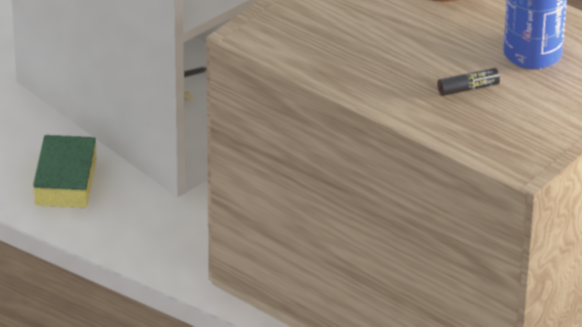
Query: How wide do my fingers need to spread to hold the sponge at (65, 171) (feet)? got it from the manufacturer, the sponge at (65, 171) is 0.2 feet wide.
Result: Using the given value, 0.2 feet.
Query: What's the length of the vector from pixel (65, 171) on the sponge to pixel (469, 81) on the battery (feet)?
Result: I get 1.8 feet.
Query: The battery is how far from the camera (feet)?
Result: That's 8.6 feet.
